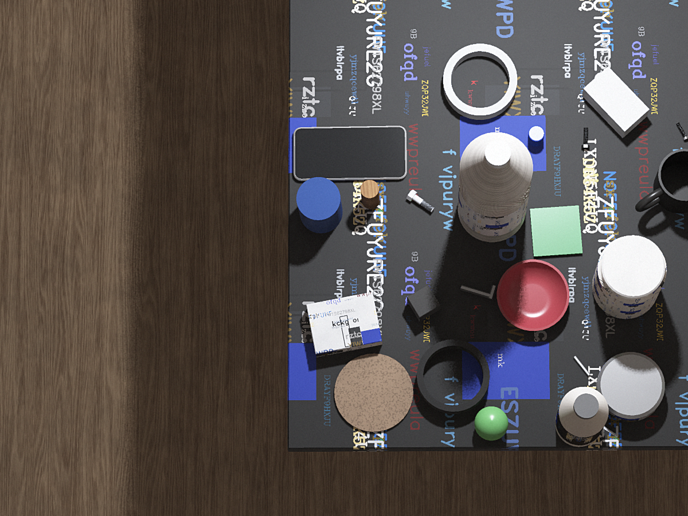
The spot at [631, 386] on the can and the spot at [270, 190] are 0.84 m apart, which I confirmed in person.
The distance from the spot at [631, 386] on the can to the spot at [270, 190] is 0.84 m.
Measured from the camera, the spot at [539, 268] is 2.73 m away.
